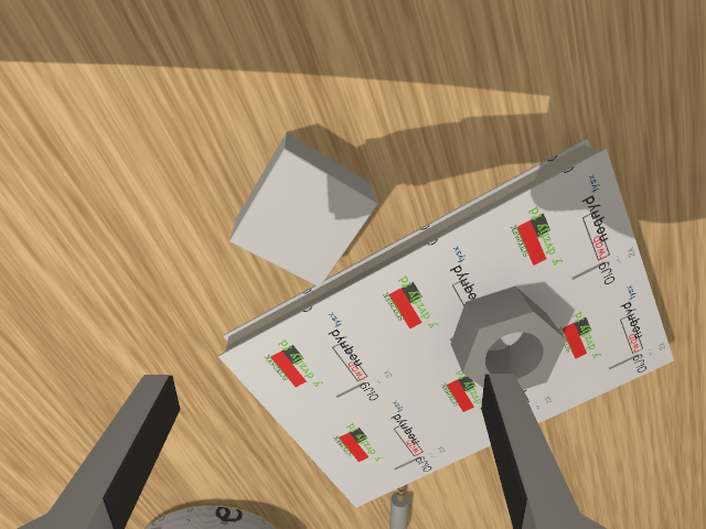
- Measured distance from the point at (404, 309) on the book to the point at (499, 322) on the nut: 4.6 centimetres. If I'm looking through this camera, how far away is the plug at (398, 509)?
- about 33.4 centimetres
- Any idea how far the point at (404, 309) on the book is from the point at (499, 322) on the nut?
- 4.6 centimetres
